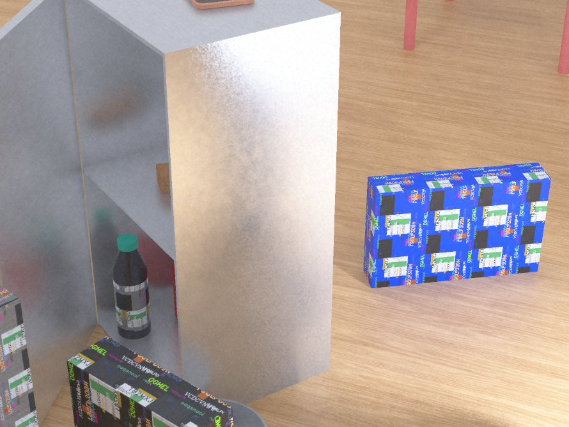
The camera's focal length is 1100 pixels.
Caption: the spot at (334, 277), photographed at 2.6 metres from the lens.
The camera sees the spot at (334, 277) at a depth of 2.6 metres.
